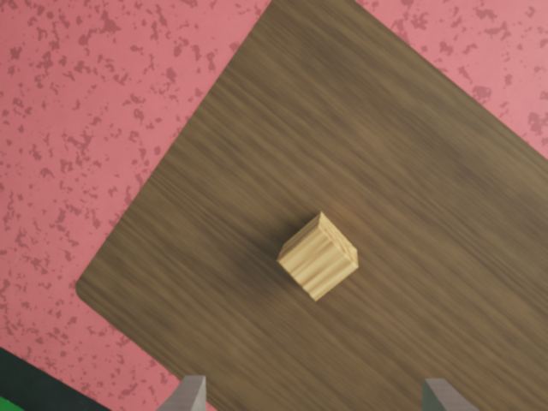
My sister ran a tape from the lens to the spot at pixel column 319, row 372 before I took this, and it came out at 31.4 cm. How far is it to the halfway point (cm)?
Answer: 15.7 cm
